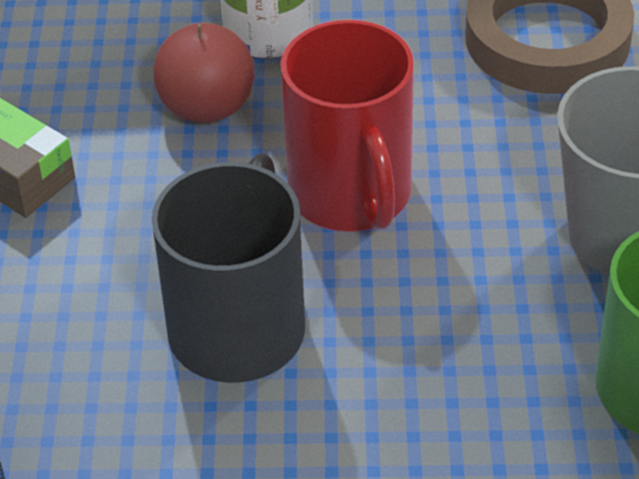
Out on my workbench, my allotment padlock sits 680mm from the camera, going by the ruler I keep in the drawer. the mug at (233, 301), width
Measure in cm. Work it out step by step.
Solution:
Distance ≈ 93.3 cm
Edge pixels: (160, 280), (301, 261)
Apparent size = √((301 − 160)² + (280 − 261)²) = 142 px
Focal length ≈ 1720 px
Real size = distance × apparent size ÷ focal length = 93.3 × 142 ÷ 1720 = 7.7 cm
